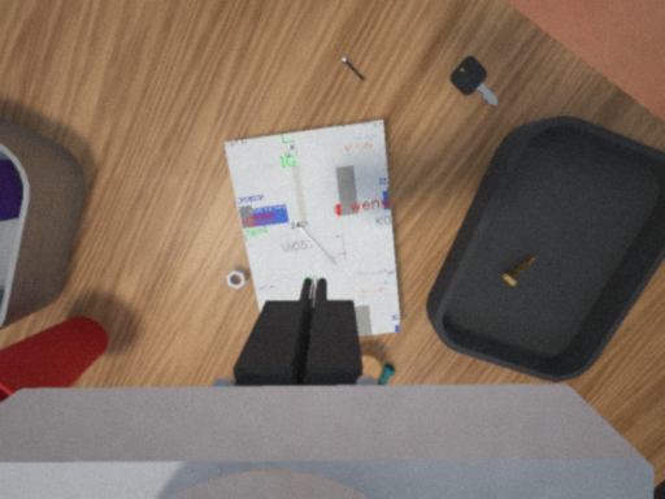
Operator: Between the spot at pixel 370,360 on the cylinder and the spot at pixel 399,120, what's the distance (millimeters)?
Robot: ~218 millimetres.
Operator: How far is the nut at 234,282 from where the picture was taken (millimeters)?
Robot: ~303 millimetres.
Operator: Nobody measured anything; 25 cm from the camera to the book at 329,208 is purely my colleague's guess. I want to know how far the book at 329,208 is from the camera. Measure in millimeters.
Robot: ~268 millimetres.
